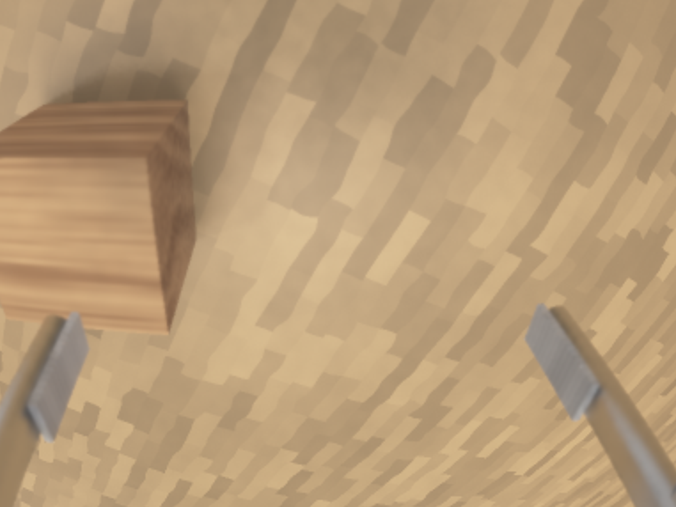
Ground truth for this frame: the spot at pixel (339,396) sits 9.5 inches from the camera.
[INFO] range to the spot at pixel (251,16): 5.5 inches
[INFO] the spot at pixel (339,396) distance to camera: 9.5 inches
